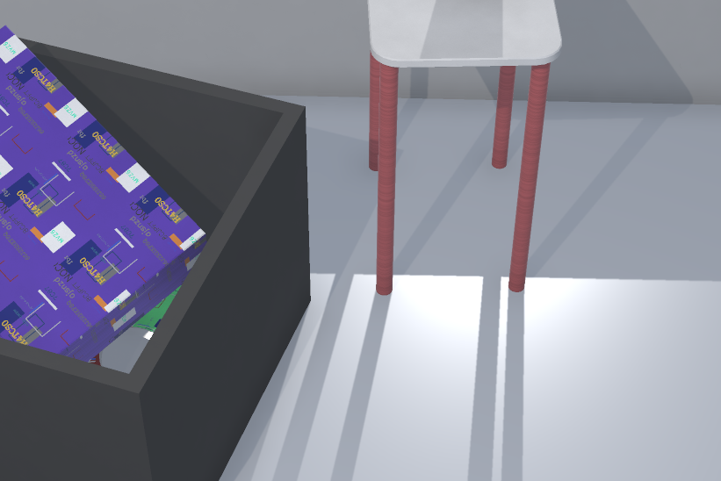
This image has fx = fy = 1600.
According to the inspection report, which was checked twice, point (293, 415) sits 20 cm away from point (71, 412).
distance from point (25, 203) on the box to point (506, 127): 38 cm
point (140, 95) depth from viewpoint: 95 cm
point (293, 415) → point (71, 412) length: 20 cm
